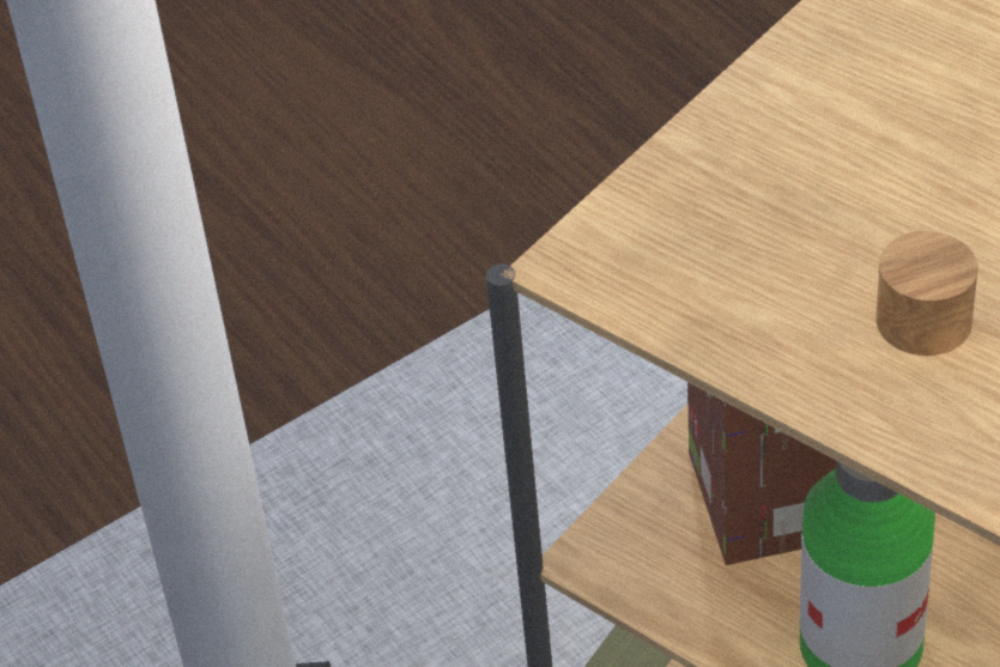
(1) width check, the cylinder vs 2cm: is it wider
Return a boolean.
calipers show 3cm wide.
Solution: true
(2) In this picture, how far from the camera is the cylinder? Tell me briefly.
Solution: 72cm from the camera.
